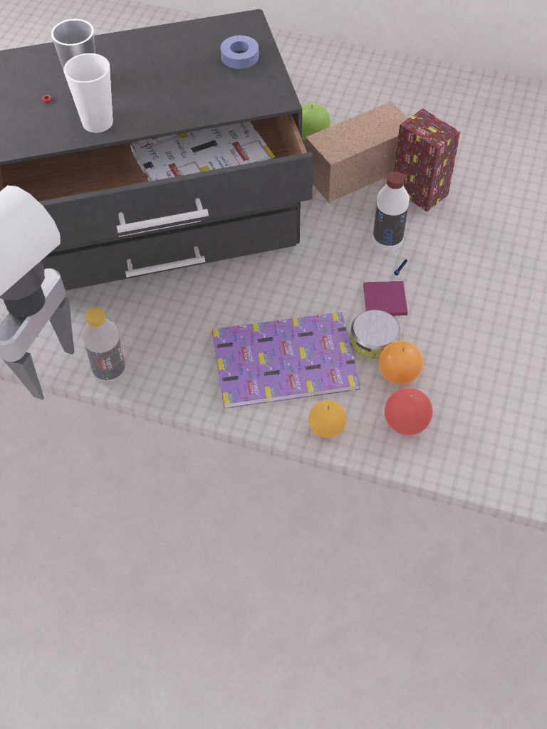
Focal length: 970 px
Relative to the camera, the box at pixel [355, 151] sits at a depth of 1.82 m.
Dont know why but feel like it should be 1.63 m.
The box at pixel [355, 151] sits 1.82 m from the camera.
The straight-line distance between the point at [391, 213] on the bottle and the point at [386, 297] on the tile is 0.15 m.
